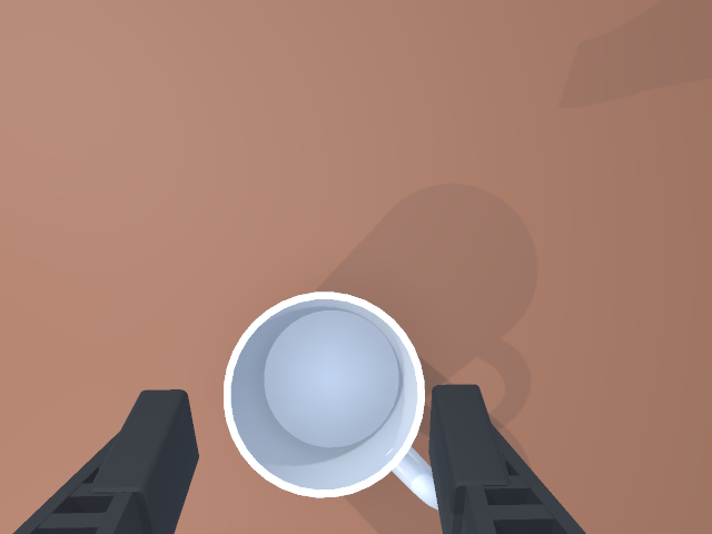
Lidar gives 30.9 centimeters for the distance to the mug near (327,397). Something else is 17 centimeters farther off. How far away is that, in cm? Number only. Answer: 47.9
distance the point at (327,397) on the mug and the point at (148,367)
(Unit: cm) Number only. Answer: 10.3
